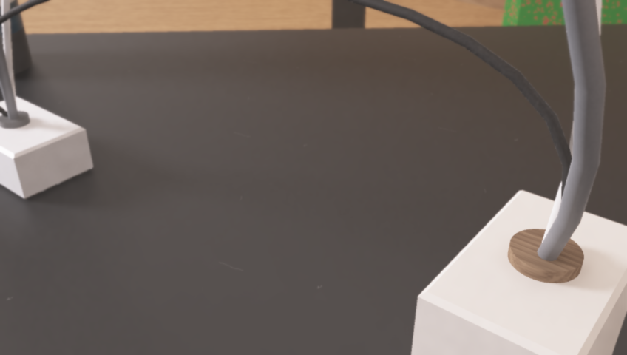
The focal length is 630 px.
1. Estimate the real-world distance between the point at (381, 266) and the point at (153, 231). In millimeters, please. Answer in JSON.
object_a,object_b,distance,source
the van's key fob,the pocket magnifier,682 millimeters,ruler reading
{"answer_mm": 148}
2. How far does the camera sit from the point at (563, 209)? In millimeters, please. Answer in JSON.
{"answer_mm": 189}
